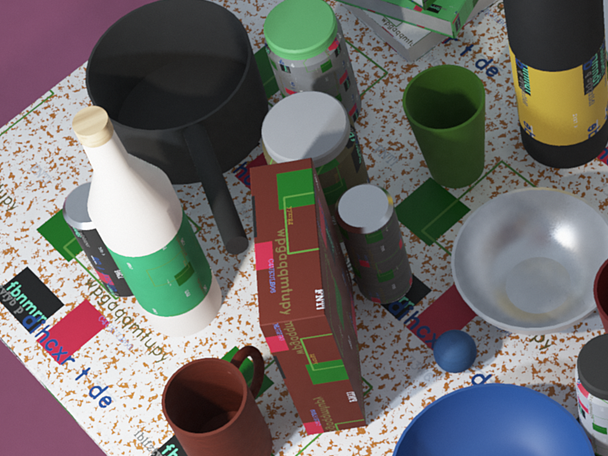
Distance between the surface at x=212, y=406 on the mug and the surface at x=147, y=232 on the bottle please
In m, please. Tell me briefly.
~0.2 meters
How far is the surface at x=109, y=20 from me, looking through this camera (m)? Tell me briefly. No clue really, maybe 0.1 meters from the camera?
Somewhere near 2.8 meters.
